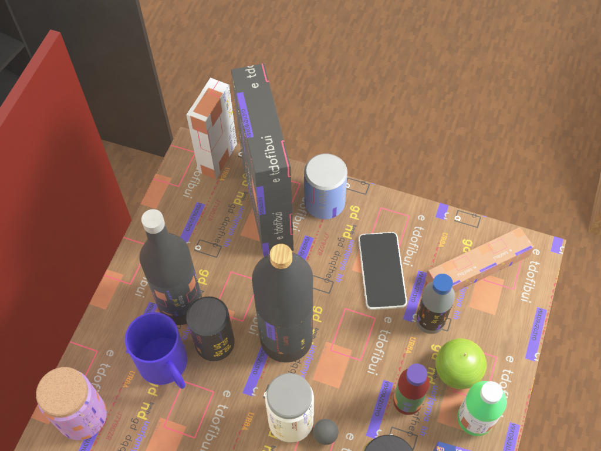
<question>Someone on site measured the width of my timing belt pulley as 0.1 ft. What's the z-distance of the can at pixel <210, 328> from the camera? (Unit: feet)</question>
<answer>4.2 ft</answer>
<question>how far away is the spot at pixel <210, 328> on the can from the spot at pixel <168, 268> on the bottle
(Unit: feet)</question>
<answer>0.4 ft</answer>
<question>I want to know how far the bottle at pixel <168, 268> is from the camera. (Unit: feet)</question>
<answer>4.1 ft</answer>
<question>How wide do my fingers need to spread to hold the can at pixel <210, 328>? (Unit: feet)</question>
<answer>0.2 ft</answer>
